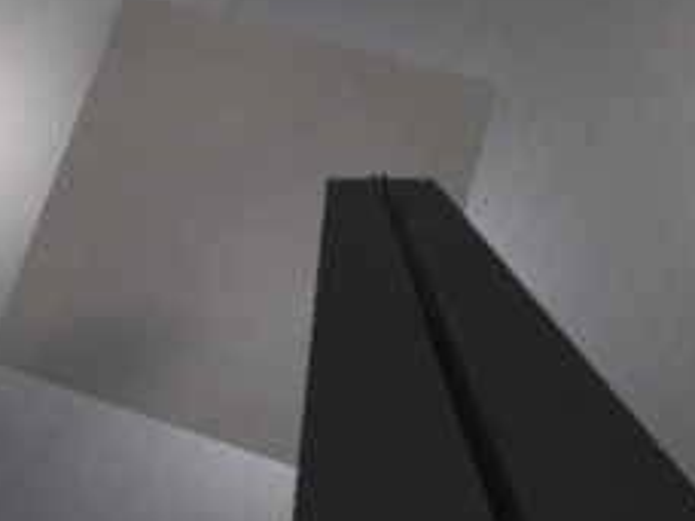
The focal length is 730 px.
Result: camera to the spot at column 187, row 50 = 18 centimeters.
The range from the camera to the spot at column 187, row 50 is 18 centimeters.
